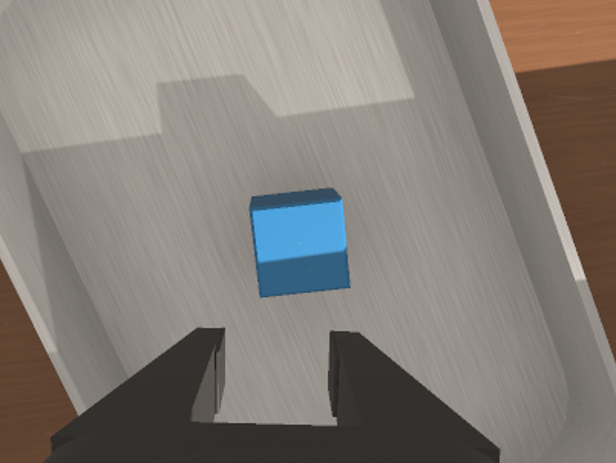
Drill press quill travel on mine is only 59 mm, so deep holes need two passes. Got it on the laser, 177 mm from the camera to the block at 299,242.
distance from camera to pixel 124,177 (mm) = 197
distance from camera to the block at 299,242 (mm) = 177
